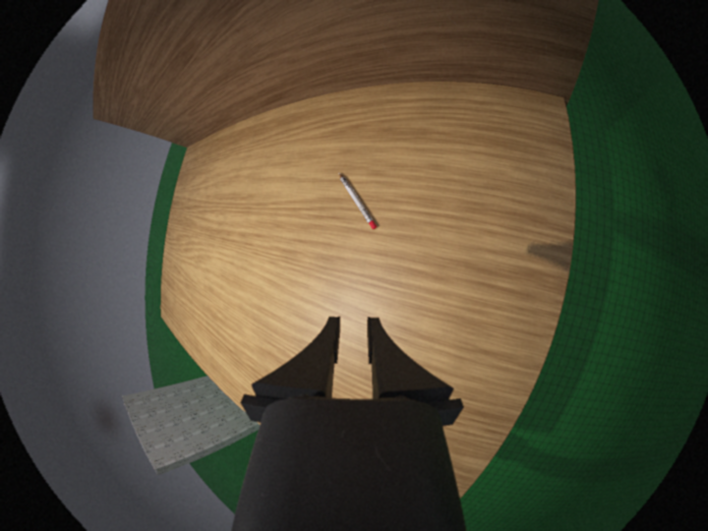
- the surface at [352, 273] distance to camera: 37.5 cm.
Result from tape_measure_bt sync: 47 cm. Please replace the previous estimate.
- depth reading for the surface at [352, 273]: 47 cm.
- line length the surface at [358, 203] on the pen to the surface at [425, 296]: 22.3 cm.
